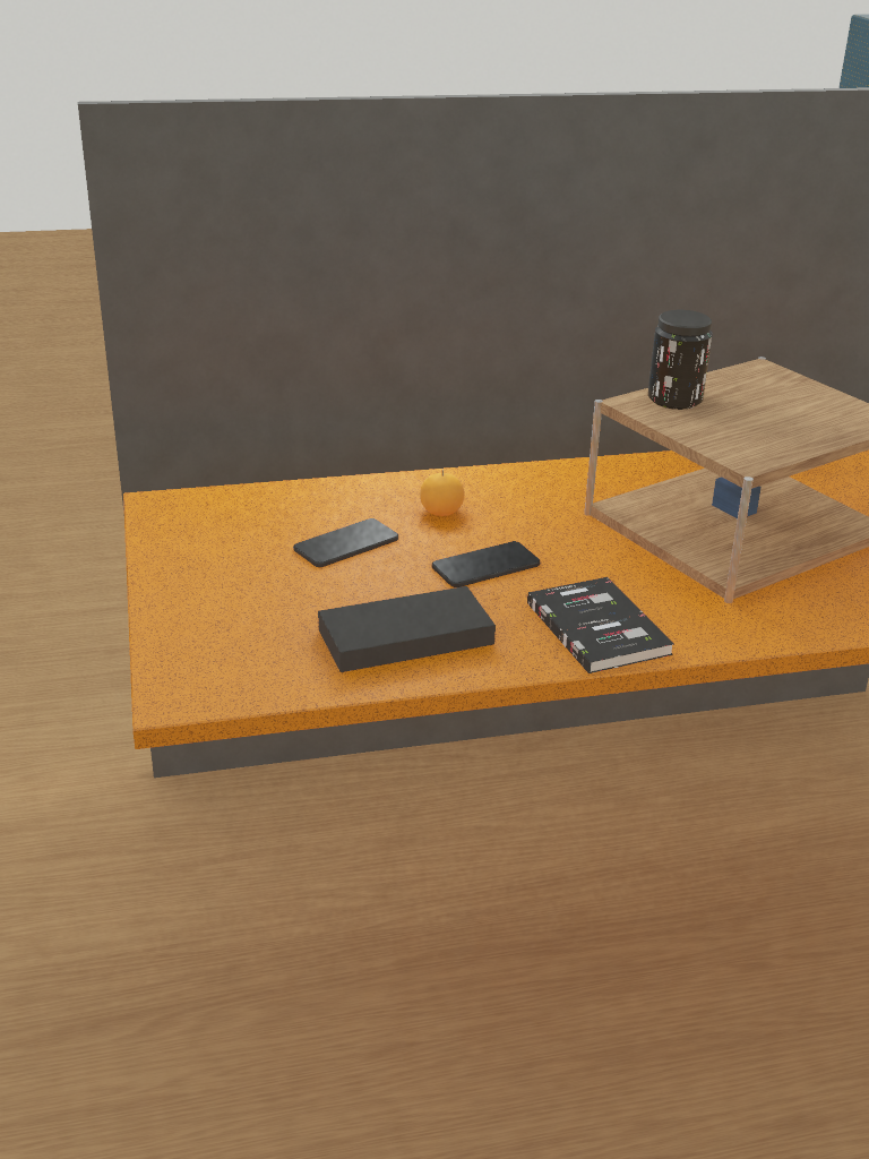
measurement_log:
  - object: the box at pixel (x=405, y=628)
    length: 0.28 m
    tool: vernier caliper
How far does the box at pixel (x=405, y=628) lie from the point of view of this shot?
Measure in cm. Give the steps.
Real size ≈ 28.0 cm (your figure)
Endpoints: (325, 642), (488, 615)
Apparent size = sqrt((488 - 325)^2 + (642 - 615)^2) = 165 px
Focal length ≈ 1280 px
Distance = focal length * real size / apparent size = 1280 * 28.0 / 165 = 217.2 cm
